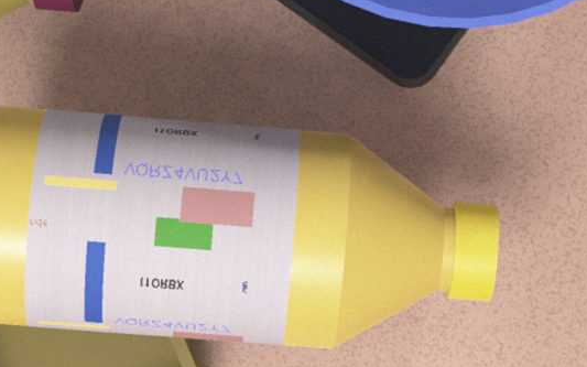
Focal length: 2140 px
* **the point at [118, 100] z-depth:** 72 centimeters.
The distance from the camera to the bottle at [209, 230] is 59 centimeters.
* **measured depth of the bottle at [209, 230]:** 59 centimeters.
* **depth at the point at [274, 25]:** 68 centimeters.
